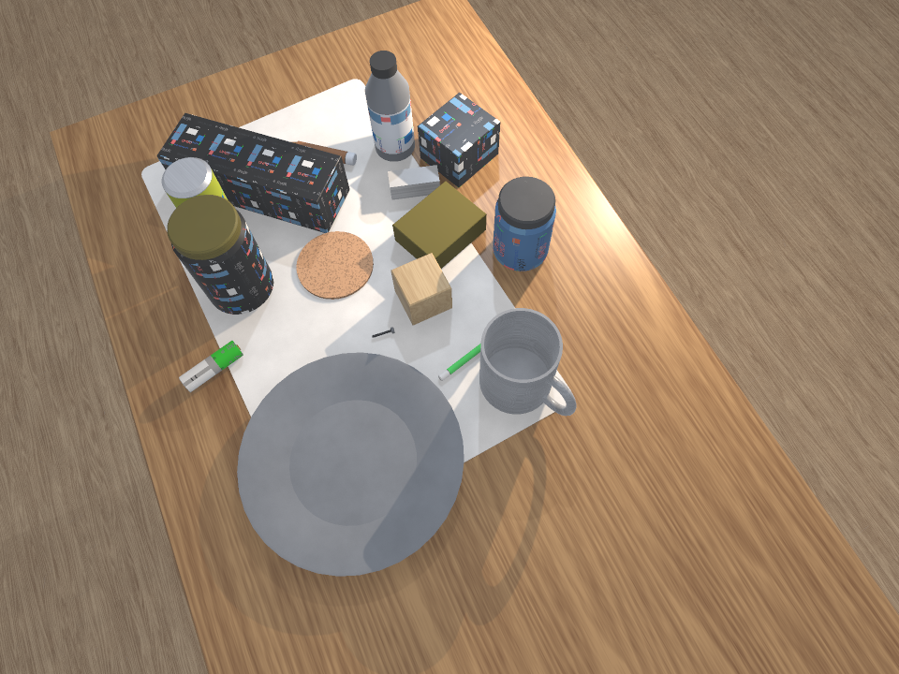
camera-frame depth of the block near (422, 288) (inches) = 29.5
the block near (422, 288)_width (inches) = 2.2
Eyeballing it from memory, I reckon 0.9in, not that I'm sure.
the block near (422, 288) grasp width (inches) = 2.2
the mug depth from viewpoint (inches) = 30
